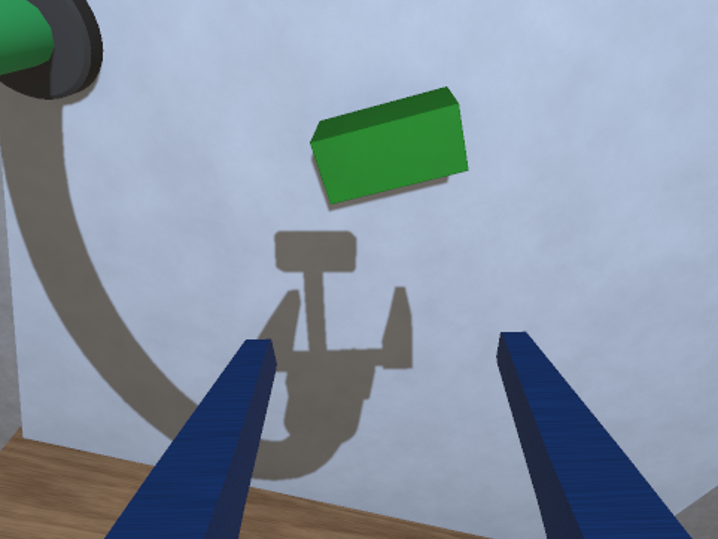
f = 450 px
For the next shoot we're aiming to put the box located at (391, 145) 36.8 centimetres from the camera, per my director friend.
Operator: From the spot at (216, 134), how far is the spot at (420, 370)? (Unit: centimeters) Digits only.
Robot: 32
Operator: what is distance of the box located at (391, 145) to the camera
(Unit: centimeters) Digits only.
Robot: 31.9
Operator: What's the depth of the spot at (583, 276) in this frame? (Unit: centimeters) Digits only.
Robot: 44
